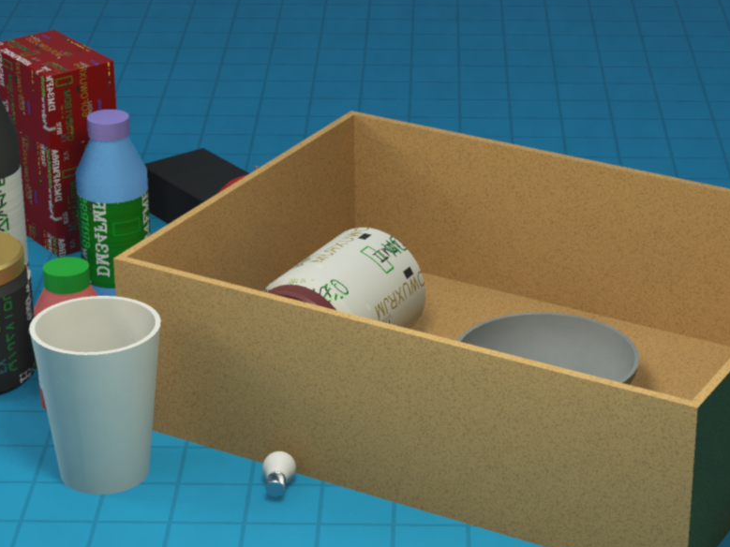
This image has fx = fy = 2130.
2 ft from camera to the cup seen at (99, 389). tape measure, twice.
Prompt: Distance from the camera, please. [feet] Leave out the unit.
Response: 2

